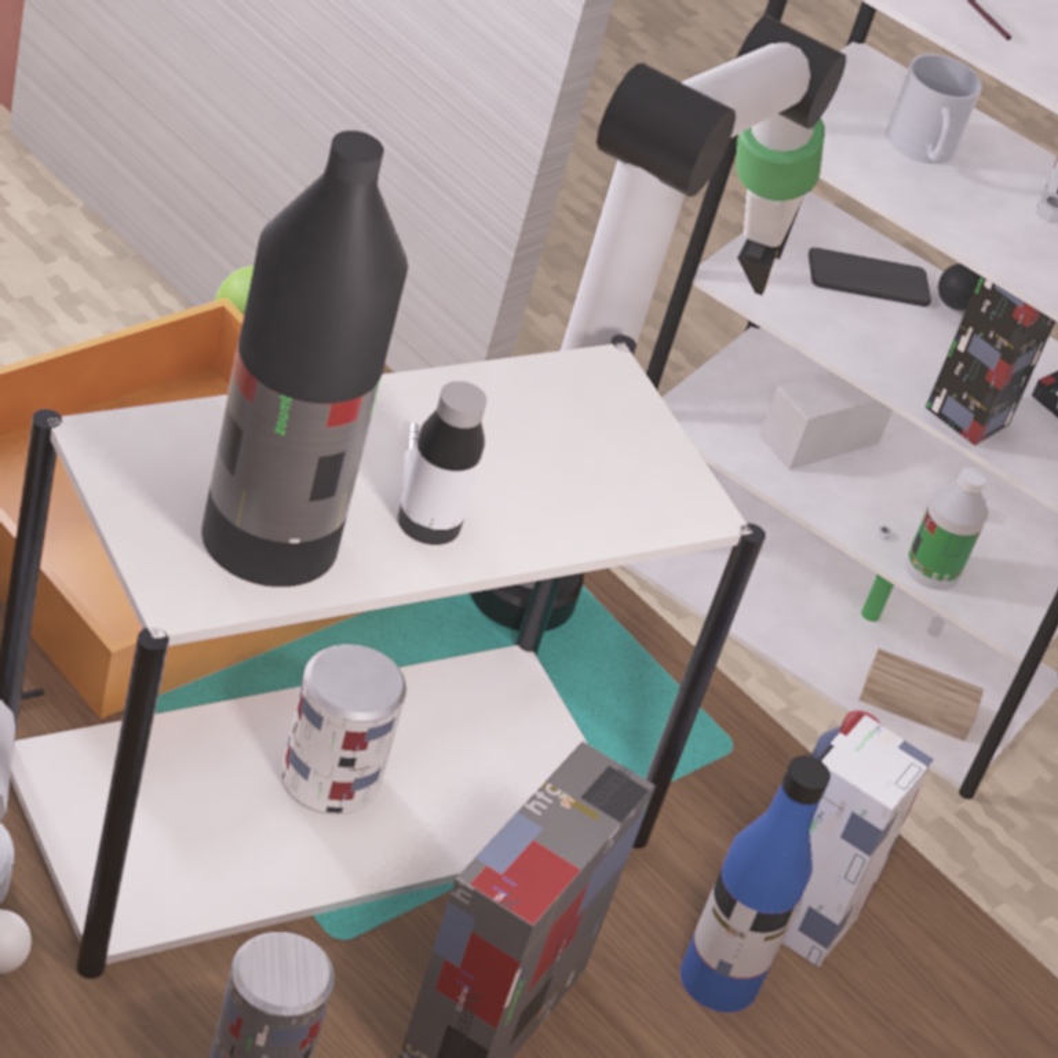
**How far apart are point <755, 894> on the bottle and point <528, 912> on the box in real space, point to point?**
about 0.22 m

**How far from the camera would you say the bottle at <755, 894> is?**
about 1.92 m

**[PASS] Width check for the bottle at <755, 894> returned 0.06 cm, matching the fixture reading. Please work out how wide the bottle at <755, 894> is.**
That 0.06 cm doesn't fit this picture. I'd estimate 0.06 m.

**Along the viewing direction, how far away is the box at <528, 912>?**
about 1.75 m

